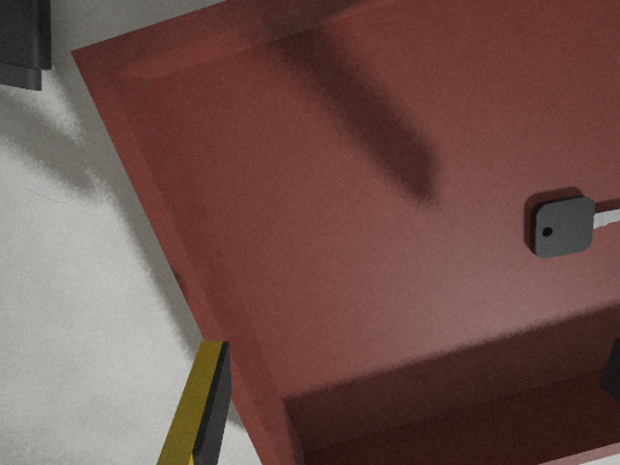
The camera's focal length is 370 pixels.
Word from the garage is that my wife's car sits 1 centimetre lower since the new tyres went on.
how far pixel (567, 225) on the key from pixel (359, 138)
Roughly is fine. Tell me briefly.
~8 centimetres
